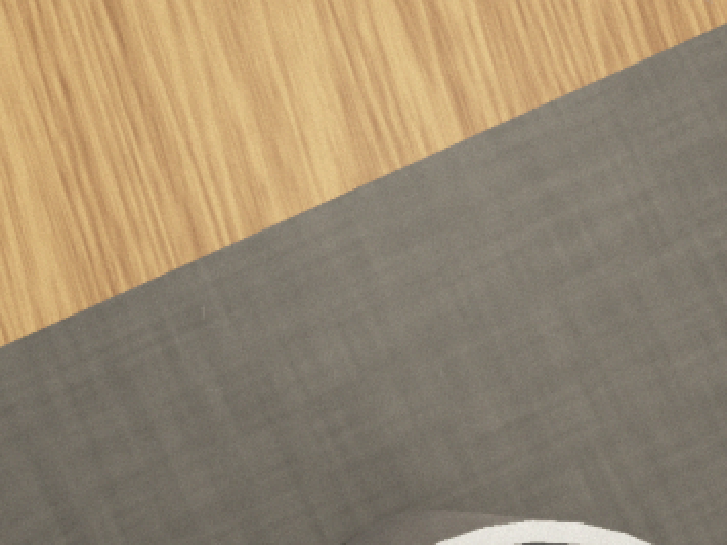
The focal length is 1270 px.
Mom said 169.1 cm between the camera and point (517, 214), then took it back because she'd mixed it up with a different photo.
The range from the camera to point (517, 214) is 30.4 cm.
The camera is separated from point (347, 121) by 30.1 cm.
